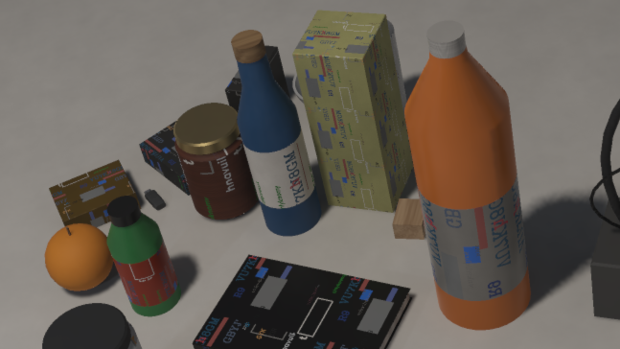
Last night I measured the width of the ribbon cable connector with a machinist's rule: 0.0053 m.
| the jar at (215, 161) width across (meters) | 0.07 |
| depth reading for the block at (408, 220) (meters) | 1.37 |
